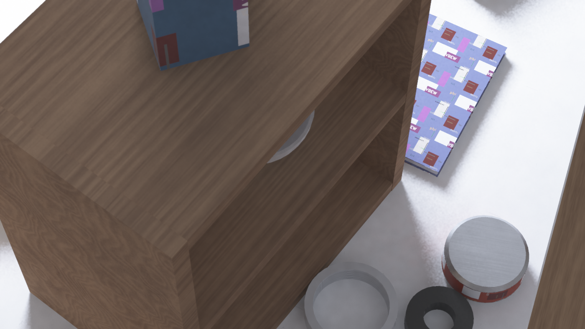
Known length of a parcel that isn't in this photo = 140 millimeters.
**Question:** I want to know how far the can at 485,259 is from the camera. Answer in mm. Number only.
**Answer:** 1354

